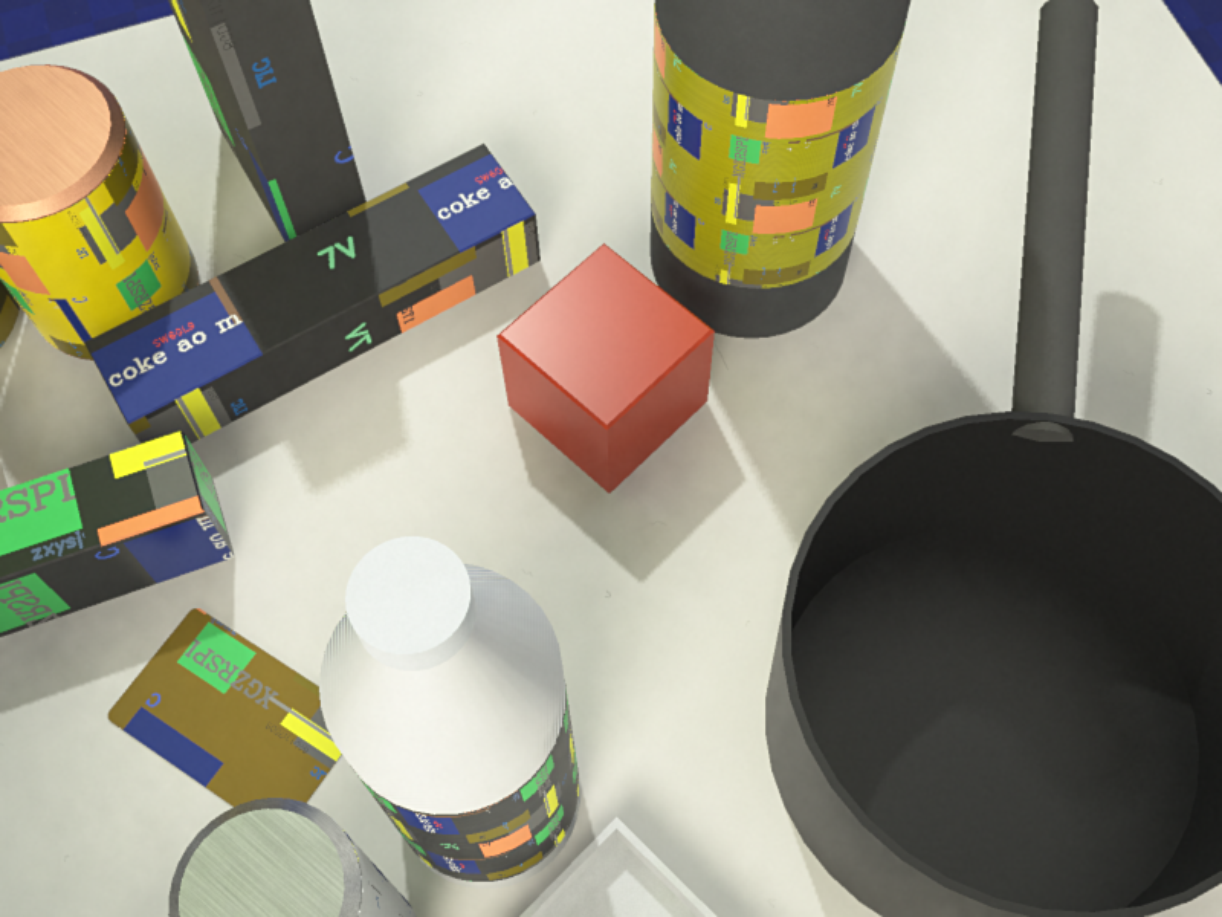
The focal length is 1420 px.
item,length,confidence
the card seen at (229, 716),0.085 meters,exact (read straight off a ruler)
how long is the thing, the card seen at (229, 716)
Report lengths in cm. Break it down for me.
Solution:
Actual size = 8.5 cm (from the question)
So the length is 8.5 cm.
